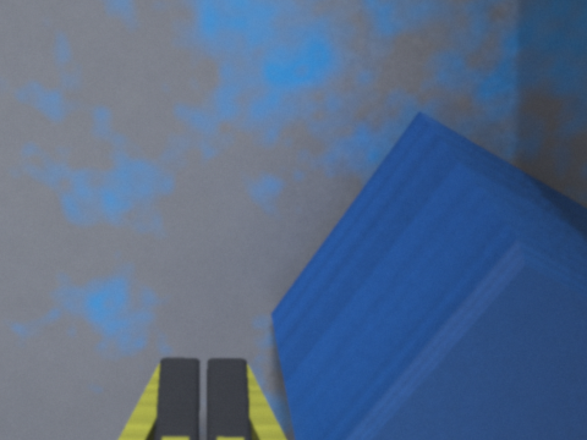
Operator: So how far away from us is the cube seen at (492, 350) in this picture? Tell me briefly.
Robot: I'd estimate 86 mm.
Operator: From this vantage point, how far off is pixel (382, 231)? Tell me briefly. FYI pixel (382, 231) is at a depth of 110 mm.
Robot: The camera is 110 mm from pixel (382, 231).
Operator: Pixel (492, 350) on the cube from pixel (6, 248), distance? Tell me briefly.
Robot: I get 73 mm.
